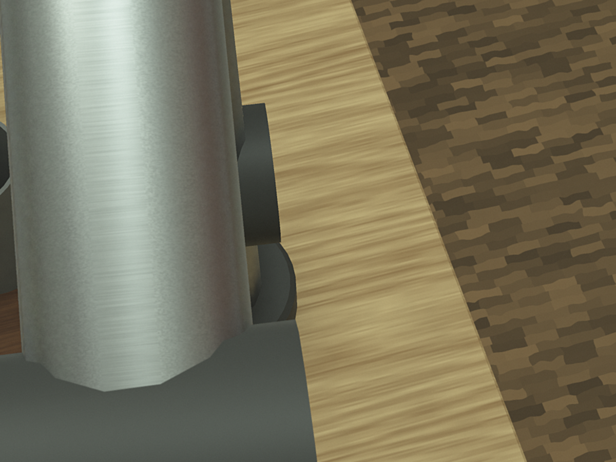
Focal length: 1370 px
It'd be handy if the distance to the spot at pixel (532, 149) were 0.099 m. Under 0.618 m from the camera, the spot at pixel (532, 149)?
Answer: No
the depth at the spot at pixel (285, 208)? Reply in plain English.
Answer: Measured from the camera, the spot at pixel (285, 208) is 1.037 m away.
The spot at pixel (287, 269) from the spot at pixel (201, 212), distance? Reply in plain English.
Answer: The vector from the spot at pixel (287, 269) to the spot at pixel (201, 212) has a length of 0.584 m.
